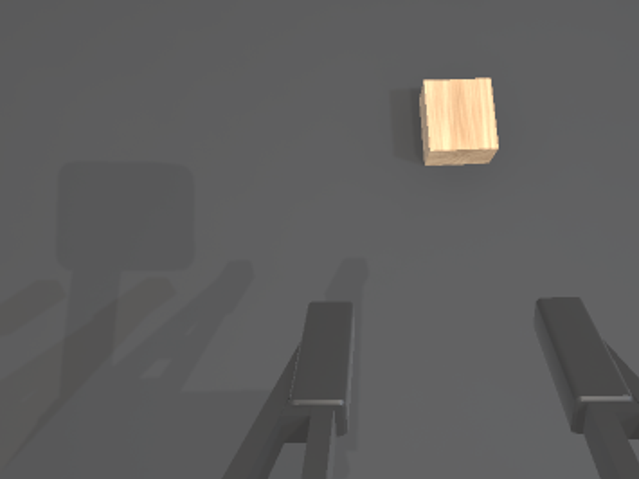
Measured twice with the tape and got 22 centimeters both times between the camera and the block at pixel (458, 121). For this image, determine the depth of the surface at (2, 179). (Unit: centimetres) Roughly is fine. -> The depth is 24 centimeters.
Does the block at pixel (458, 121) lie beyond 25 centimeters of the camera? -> no
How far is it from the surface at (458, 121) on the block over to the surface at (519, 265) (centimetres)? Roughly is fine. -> Straight line: 6 centimeters.
